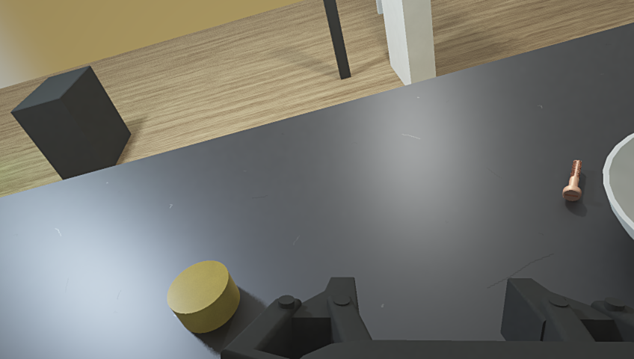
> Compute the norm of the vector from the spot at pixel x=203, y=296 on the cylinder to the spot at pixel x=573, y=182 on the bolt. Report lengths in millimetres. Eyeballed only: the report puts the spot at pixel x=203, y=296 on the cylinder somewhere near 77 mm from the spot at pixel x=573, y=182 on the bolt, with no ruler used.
274 mm
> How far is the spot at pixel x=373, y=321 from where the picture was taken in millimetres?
258 mm
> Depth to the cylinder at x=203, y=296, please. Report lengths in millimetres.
277 mm
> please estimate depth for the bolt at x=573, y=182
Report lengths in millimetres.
296 mm
